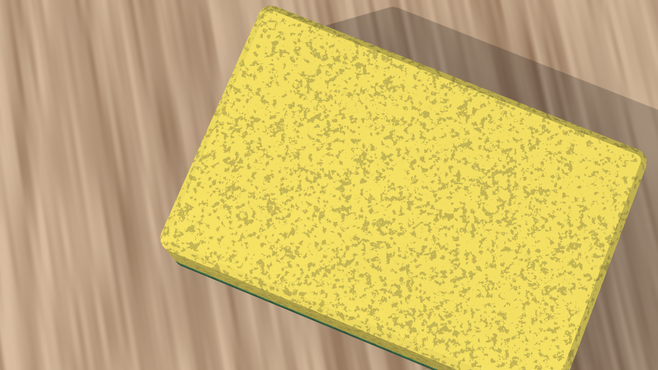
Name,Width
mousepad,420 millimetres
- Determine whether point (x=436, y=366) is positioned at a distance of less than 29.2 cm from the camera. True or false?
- false
